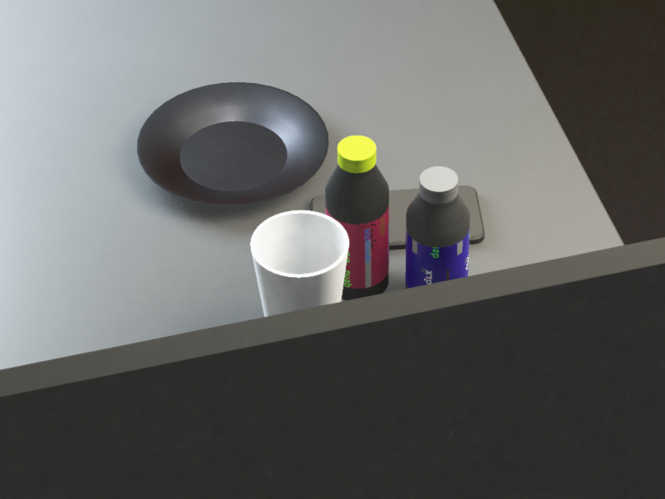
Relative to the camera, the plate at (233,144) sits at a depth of 2.1 m.
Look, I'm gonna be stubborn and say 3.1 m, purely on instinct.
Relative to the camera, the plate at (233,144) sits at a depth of 2.1 m.
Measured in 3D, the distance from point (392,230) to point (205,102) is 0.2 m.
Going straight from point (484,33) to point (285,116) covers 0.2 m.
